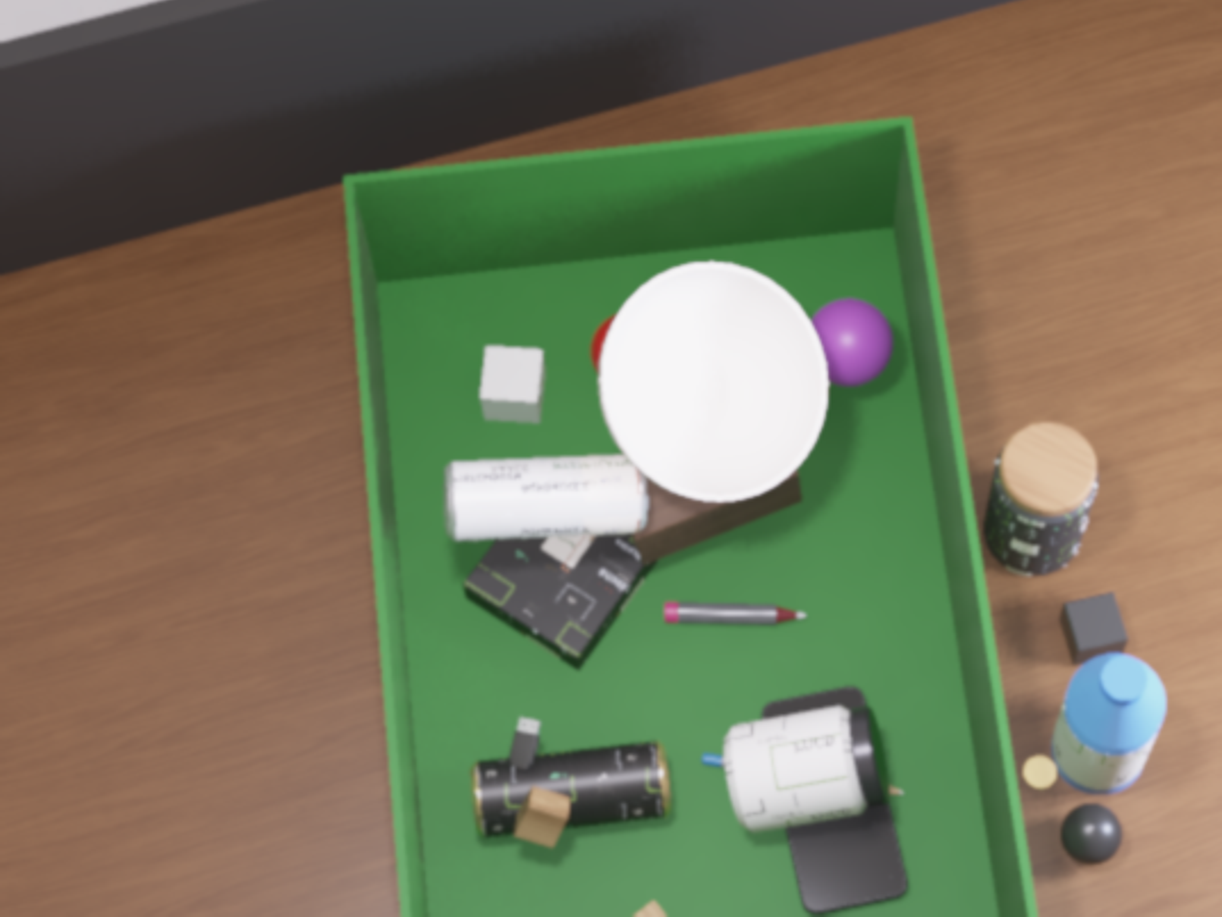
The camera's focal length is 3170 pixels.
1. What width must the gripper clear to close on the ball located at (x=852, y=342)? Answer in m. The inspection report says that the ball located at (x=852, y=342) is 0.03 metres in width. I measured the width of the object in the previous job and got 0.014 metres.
No need to estimate: it's 0.03 metres.
